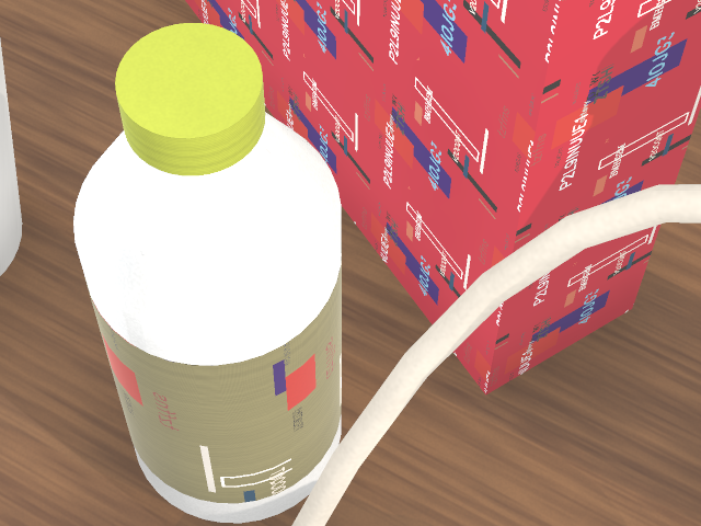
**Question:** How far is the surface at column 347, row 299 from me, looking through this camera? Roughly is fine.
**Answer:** ~46 centimetres

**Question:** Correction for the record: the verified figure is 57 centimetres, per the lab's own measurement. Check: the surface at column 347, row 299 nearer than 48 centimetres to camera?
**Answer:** nope

